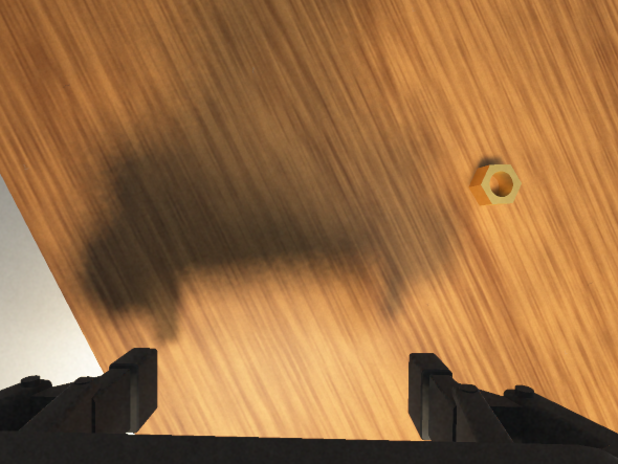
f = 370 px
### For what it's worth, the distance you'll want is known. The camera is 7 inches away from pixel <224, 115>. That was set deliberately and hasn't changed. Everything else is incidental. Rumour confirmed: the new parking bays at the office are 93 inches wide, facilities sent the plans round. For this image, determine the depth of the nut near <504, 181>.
8 inches

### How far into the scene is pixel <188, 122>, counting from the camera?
7 inches

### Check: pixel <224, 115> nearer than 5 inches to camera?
No

